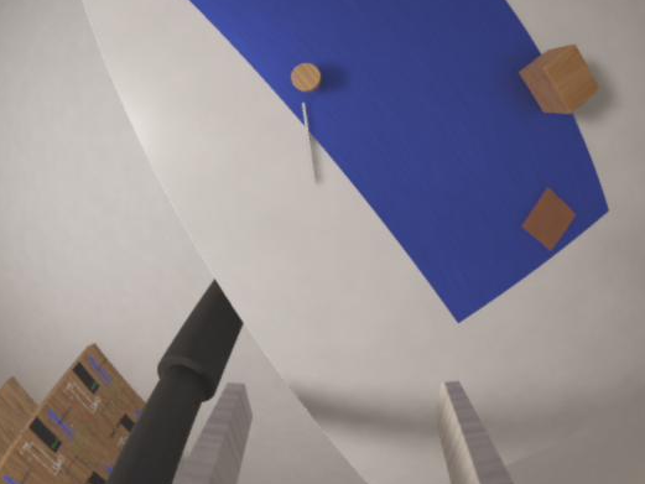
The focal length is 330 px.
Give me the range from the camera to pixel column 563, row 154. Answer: 290 millimetres.
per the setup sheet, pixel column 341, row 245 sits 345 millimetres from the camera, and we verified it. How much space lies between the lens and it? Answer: 345 millimetres.
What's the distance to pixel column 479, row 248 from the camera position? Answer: 336 millimetres.
